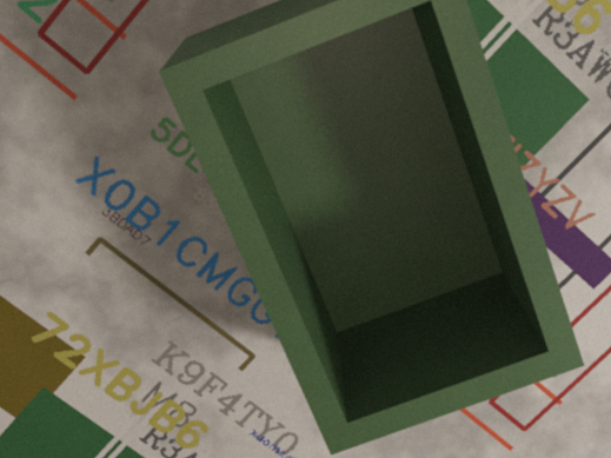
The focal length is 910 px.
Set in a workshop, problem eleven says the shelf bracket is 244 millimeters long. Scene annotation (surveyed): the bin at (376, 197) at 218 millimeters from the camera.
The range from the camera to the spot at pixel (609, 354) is 236 millimeters.
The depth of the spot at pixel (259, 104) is 210 millimeters.
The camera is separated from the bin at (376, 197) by 218 millimeters.
